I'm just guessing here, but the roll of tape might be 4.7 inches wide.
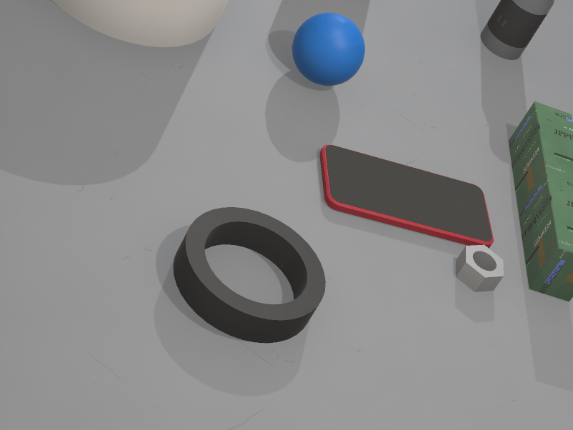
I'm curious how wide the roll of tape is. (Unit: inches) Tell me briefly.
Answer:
Roughly 4 inches.
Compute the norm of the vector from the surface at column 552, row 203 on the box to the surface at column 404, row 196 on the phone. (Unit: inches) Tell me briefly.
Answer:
About 4.6 inches.
